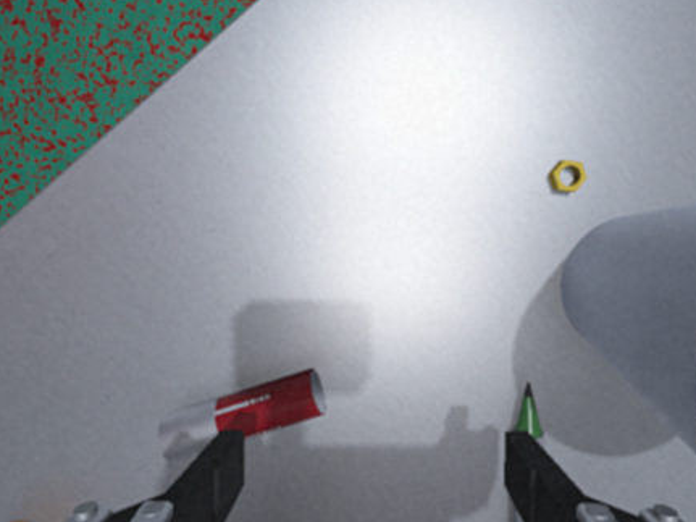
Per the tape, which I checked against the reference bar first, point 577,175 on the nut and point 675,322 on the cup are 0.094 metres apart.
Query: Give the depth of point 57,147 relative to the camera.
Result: 0.836 metres.
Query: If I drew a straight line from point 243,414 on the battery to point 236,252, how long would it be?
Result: 0.069 metres.
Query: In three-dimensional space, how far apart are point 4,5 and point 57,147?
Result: 0.269 metres.
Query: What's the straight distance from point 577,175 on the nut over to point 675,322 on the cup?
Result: 0.094 metres.
